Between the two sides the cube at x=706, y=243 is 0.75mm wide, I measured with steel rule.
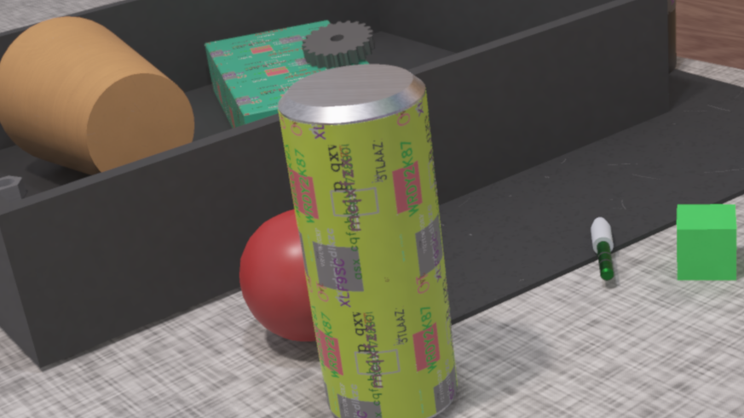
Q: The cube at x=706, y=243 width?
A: I think there's been a mix-up: it looks like 25mm, not 0.75mm.
